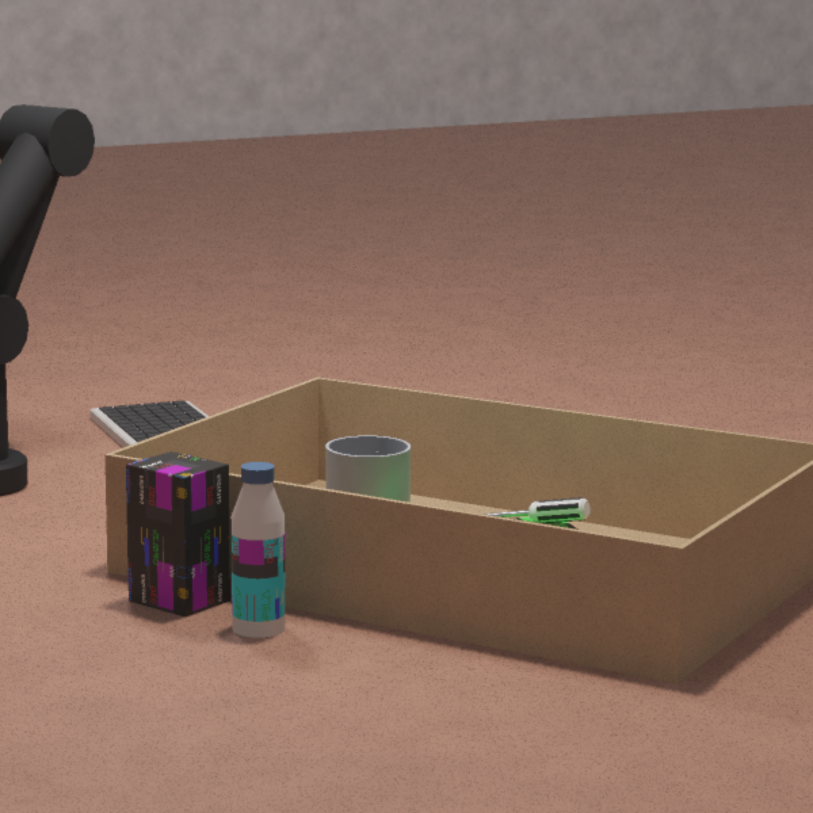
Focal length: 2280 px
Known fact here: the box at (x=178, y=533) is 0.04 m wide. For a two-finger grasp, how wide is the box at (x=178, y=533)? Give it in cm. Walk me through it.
Real size: about 4.0 cm (your figure)
There's nothing to calculate: the width is 4.0 cm.
